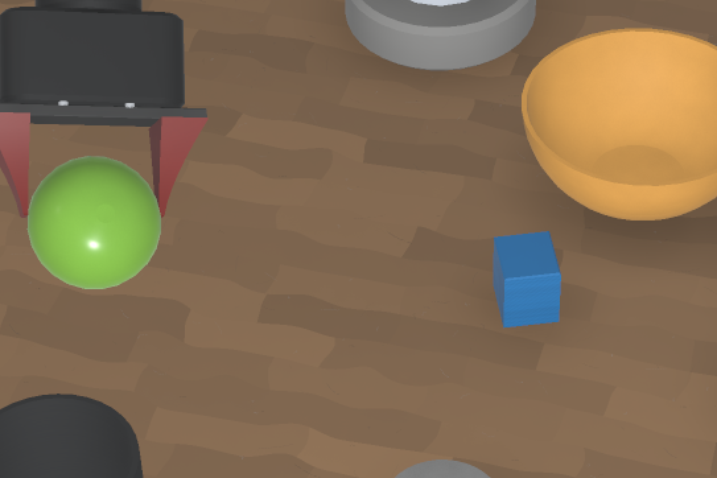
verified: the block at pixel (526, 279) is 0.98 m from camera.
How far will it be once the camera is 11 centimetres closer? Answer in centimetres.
87

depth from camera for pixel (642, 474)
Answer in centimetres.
94

